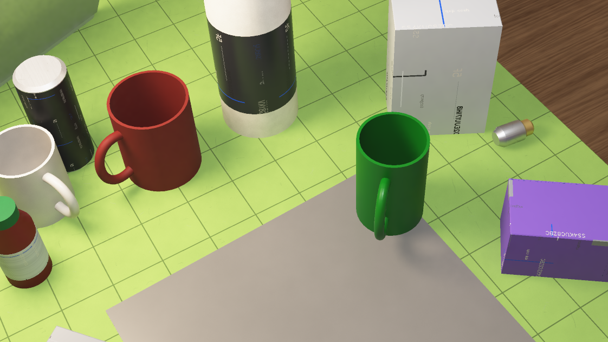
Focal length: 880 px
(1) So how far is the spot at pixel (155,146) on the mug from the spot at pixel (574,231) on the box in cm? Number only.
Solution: 42.1
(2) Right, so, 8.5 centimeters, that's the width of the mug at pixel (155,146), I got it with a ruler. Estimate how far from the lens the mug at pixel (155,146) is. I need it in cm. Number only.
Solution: 82.3
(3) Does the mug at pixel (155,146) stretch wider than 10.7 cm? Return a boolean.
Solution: False
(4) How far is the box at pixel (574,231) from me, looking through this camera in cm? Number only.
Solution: 76.1
